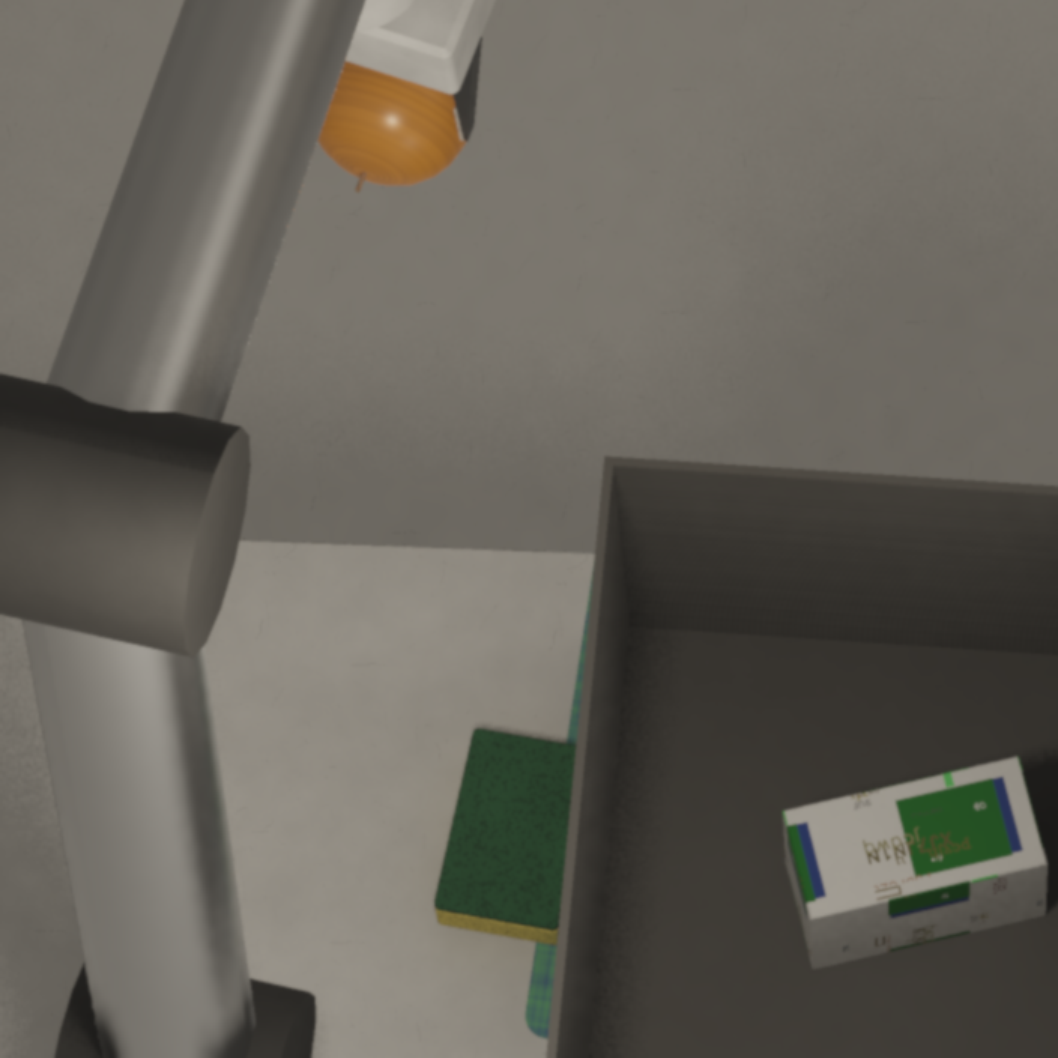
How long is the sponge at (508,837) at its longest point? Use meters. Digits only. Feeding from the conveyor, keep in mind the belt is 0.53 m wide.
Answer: 0.11
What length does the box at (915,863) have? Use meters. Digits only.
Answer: 0.13
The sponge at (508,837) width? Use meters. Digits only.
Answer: 0.06
